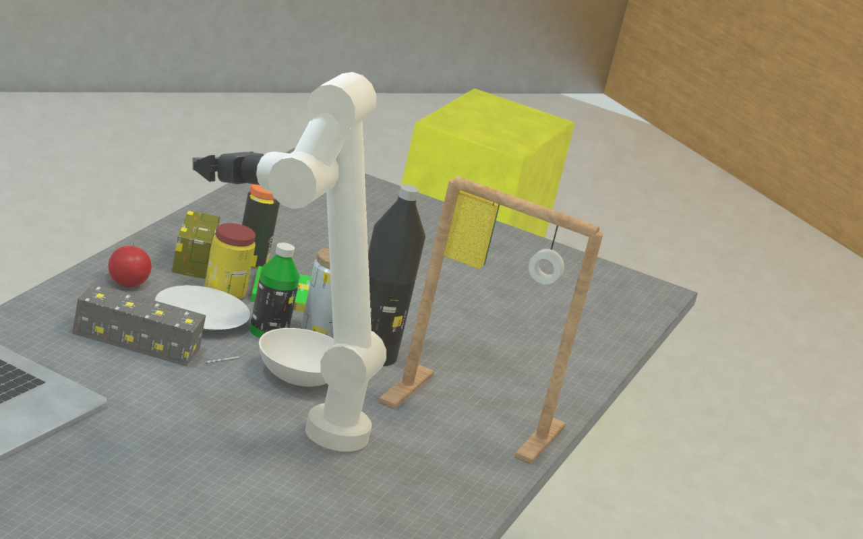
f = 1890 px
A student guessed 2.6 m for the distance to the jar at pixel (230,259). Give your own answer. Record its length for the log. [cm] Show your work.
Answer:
Distance ≈ 328.5 cm
Opposite edges: (224, 291), (237, 223)
Apparent size = √((237 - 224)² + (291 - 223)²) = 69 px
Physical size = distance × apparent size / focal length = 328.5 × 69 / 1890 = 12.0 cm
